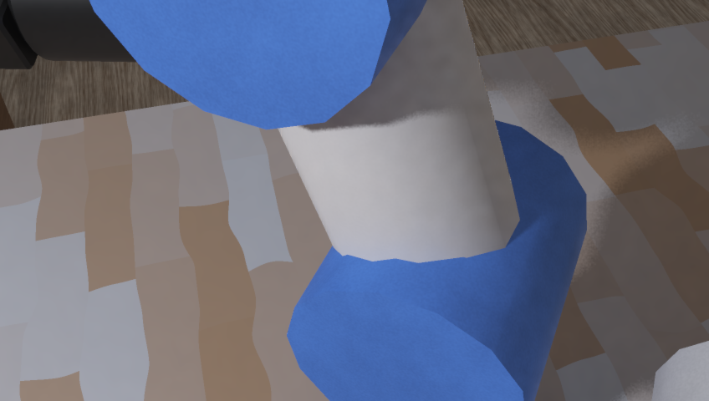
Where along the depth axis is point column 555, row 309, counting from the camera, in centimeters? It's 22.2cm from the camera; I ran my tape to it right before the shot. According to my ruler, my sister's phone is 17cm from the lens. Depth: 22.2cm.
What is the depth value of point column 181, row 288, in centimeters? Depth: 42.4cm.
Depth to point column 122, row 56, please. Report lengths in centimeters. 27.3cm.
